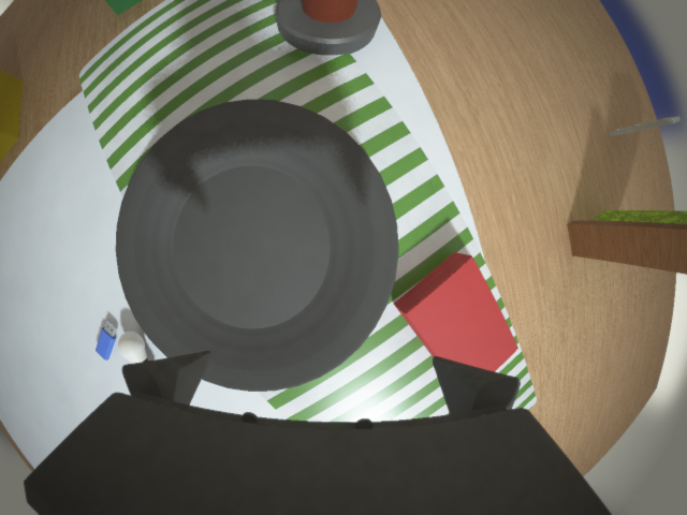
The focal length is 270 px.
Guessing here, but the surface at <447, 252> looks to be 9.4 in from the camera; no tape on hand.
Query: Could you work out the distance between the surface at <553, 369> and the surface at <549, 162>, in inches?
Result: 54.1
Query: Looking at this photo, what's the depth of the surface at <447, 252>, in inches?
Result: 8.4
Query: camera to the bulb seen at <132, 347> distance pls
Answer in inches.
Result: 6.7
